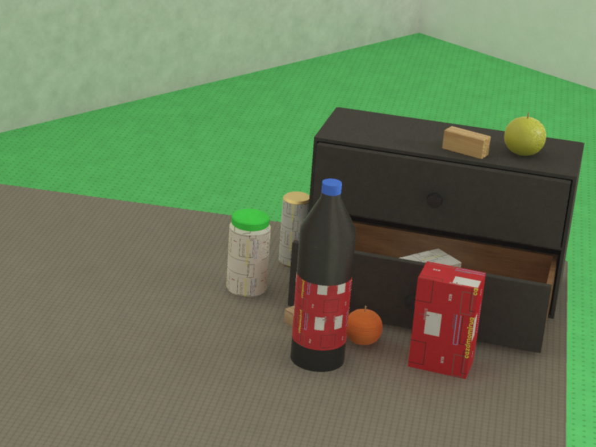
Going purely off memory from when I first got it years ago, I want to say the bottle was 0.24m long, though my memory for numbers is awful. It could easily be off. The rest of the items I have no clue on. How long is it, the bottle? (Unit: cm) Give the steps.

Depth ≈ 214.9 cm
Opposite edges: (317, 371), (332, 179)
Span in the image = sqrt((332 - 317)^2 + (371 - 179)^2) = 193 px
Focal length ≈ 1370 px
Physical span = depth * span in the image / focal length = 214.9 * 193 / 1370 = 30.3 cm
